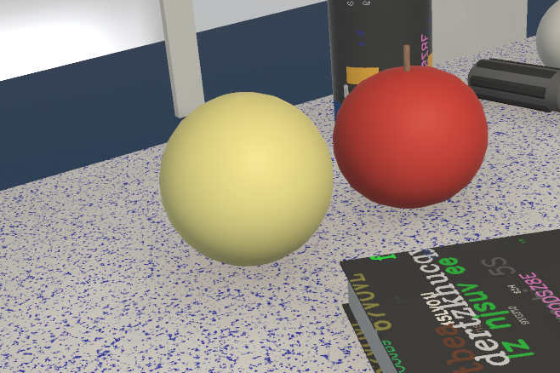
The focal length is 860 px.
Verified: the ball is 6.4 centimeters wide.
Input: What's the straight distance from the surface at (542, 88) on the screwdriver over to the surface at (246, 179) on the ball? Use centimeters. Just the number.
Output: 22.3
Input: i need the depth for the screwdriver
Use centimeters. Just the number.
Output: 43.9
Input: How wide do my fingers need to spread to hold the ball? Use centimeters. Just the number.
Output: 6.4
